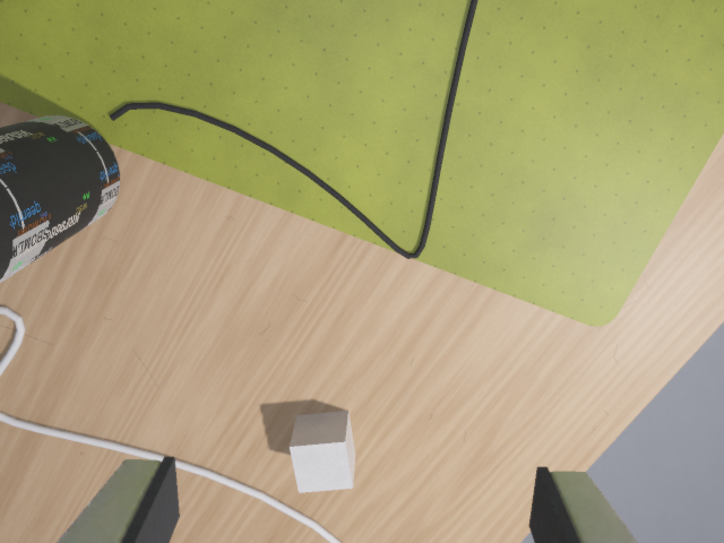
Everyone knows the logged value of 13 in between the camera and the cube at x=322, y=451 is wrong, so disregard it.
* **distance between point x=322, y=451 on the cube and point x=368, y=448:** 1.6 in
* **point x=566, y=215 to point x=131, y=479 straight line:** 10.1 in
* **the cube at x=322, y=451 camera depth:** 13.1 in
